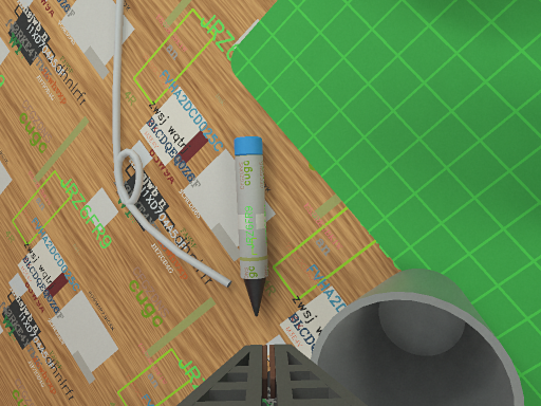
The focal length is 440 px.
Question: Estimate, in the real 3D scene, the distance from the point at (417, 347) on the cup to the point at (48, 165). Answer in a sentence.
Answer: A straight line from the point at (417, 347) on the cup to the point at (48, 165) would be 309 millimeters long.

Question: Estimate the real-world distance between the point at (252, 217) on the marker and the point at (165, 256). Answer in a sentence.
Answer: A string stretched from the point at (252, 217) on the marker to the point at (165, 256) would measure 86 millimeters.

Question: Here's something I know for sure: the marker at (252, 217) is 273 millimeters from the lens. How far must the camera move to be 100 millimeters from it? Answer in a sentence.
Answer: It works out to 173 millimeters.

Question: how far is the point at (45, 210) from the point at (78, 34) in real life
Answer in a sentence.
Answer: Going straight from the point at (78, 34) to the point at (45, 210) covers 144 millimeters.

